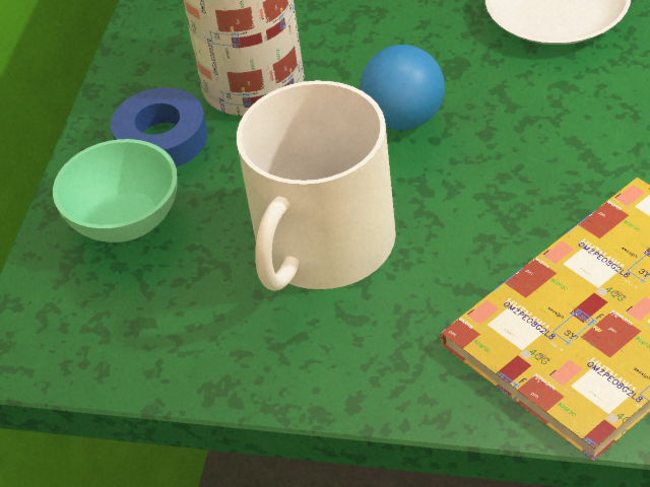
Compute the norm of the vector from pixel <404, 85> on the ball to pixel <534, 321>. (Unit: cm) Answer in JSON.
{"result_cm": 19.6}
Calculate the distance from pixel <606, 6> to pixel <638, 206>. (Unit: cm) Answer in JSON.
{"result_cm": 20.9}
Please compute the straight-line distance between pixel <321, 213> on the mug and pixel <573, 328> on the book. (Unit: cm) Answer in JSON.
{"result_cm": 16.5}
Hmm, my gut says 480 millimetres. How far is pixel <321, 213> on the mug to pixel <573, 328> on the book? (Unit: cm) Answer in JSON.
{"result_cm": 16.5}
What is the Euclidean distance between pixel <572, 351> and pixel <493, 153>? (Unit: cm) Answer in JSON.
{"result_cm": 18.8}
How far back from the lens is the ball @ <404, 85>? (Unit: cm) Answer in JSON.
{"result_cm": 104.6}
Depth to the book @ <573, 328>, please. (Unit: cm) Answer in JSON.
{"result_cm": 93.9}
